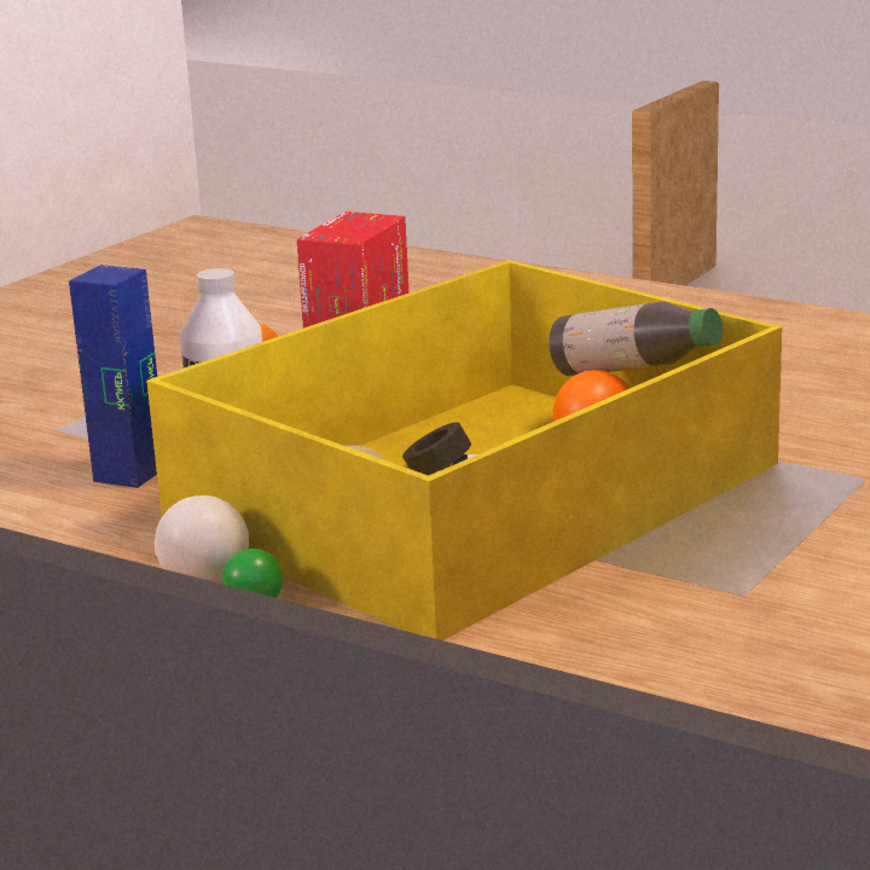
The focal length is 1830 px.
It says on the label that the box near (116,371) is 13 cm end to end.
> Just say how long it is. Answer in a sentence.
The stated value is 13 cm.
